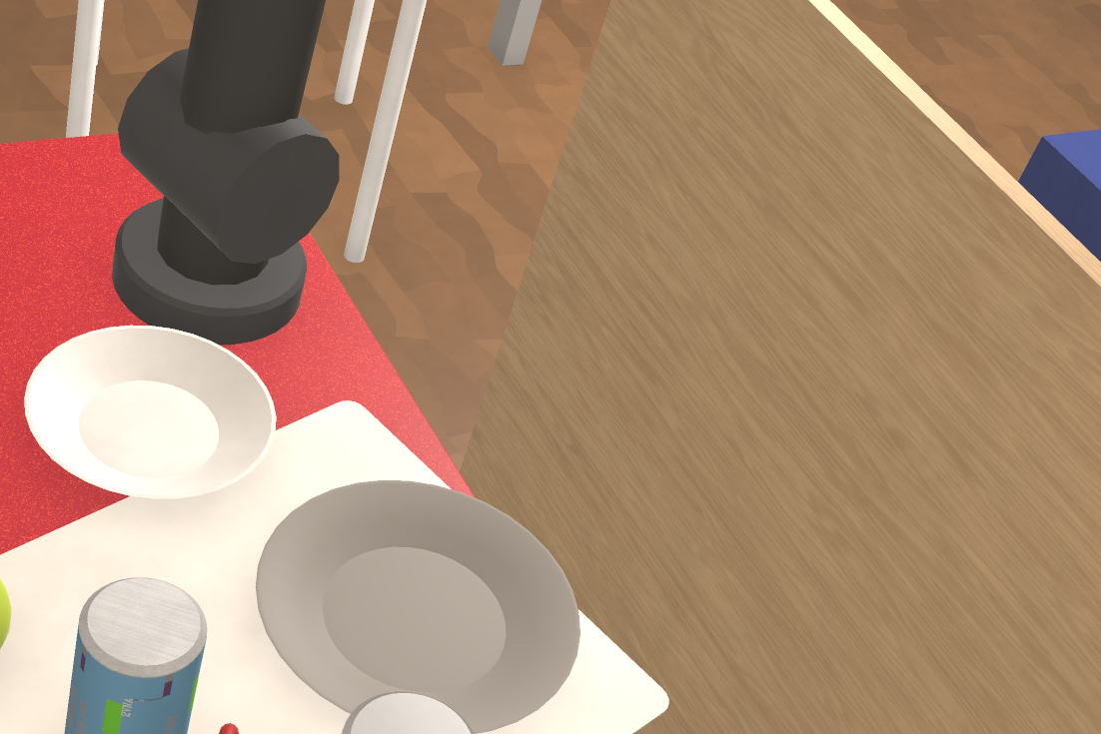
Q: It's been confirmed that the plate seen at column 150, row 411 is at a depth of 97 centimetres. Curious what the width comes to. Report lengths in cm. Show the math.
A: Depth = 97.0 cm, as given
Opposite edges: (25, 412), (274, 412)
Span in the image = 274 − 25 = 249 px
Focal length ≈ 1770 px
True span = depth × span in the image / focal length = 97.0 × 249 / 1770 = 13.6 cm
